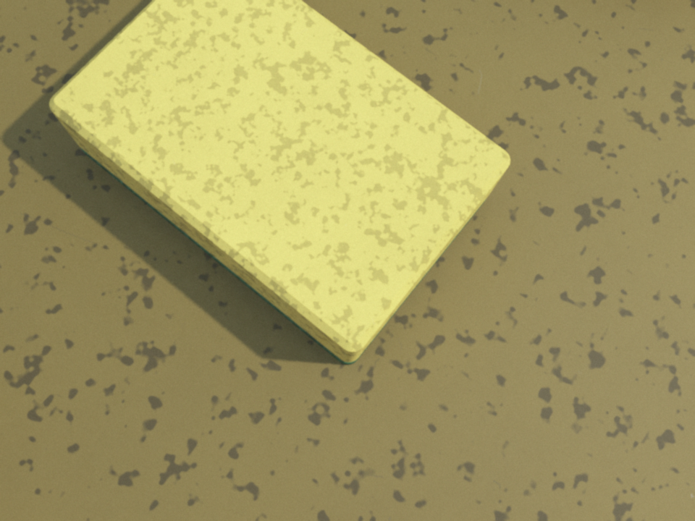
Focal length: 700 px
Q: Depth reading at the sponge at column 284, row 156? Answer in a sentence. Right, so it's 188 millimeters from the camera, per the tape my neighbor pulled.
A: The camera sees the sponge at column 284, row 156 at a depth of 188 millimeters.
